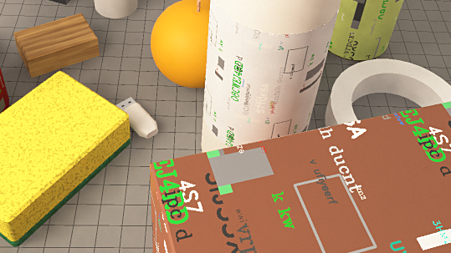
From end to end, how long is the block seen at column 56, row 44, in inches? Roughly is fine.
2 inches
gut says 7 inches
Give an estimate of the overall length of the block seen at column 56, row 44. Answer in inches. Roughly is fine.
2 inches
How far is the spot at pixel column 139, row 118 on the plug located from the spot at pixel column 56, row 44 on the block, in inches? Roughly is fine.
4 inches
